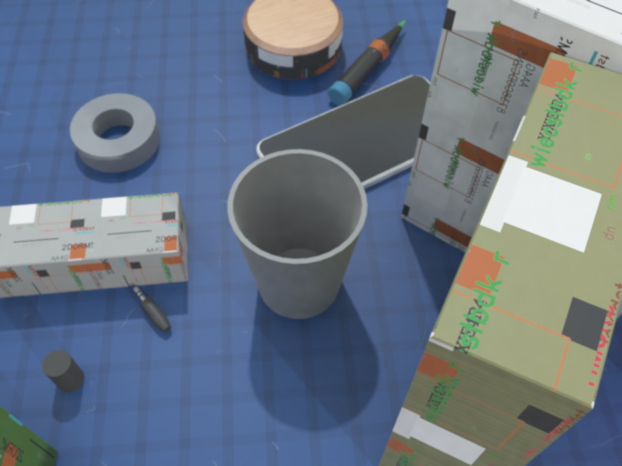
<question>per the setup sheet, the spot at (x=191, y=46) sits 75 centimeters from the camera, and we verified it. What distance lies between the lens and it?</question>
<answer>75 centimeters</answer>
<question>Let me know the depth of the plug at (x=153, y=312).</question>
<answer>approximately 55.4 centimeters</answer>
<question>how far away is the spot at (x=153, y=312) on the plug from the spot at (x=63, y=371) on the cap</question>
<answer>approximately 8.8 centimeters</answer>
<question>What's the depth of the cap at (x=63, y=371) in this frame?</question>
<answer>approximately 50 centimeters</answer>
